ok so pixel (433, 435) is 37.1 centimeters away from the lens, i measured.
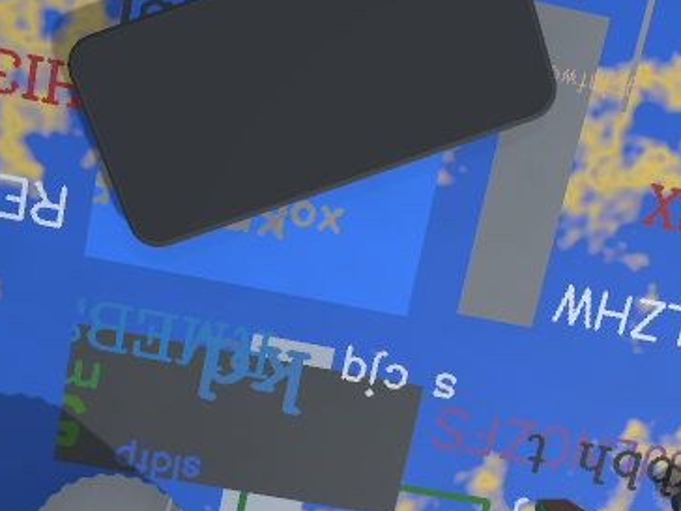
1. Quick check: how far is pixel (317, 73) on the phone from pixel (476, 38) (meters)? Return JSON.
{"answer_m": 0.062}
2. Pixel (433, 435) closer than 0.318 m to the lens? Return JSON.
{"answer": false}
